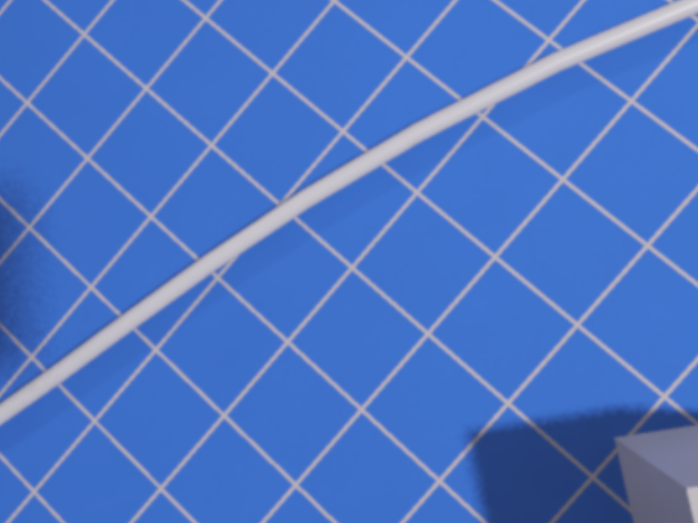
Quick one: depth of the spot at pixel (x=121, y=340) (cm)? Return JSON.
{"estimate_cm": 14}
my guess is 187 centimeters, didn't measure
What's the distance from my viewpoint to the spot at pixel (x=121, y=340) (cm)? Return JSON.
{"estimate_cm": 14}
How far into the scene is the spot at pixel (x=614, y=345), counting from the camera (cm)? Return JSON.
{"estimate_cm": 13}
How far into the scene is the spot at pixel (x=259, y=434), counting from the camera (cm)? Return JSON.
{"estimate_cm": 14}
